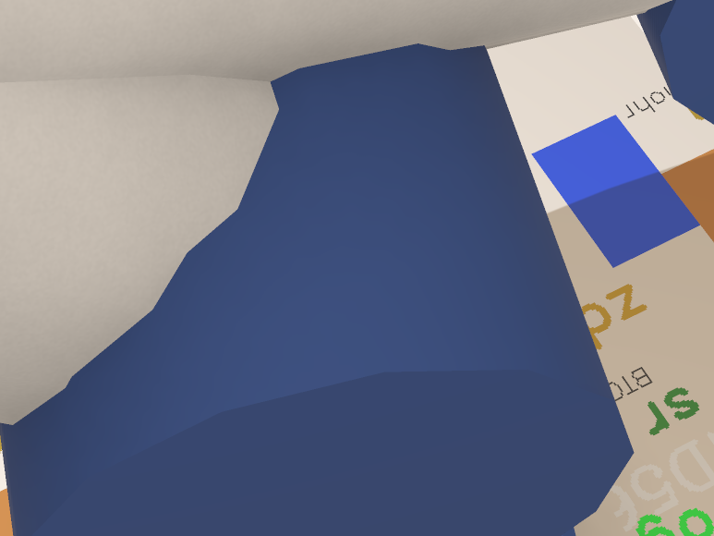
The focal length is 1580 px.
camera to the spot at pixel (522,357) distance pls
9.4 inches.
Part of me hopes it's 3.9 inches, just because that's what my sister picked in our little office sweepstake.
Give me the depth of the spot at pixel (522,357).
9.4 inches.
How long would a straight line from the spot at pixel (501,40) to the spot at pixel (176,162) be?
3.2 inches.
